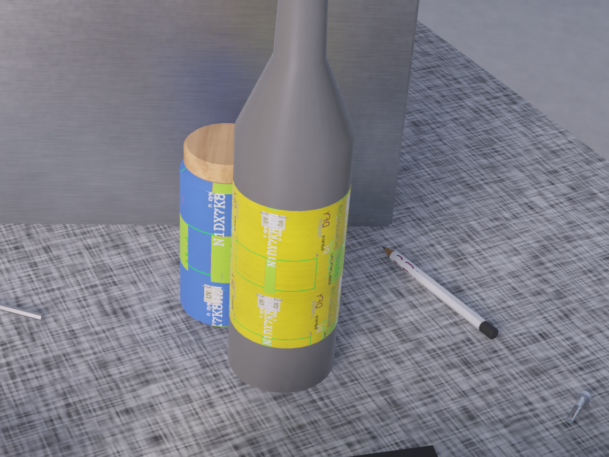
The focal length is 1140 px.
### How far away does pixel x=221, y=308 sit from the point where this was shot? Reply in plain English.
About 82.2 centimeters from the camera.

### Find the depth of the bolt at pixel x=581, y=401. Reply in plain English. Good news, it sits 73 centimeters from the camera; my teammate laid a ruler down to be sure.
The depth is 73 centimeters.

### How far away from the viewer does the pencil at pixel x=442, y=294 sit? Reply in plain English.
81.4 centimeters.

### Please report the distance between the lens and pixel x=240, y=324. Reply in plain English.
The camera is 71.4 centimeters from pixel x=240, y=324.

